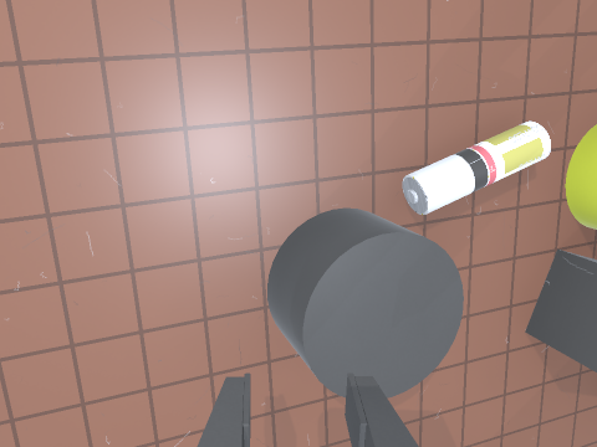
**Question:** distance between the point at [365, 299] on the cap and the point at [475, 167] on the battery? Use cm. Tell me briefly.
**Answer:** About 6.1 centimetres, straight-line.

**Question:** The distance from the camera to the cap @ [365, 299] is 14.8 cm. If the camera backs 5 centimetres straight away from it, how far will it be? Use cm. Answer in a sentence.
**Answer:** That would be 19.8 centimetres.

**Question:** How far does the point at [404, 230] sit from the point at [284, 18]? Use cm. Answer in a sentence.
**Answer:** It comes to 7.1 centimetres.

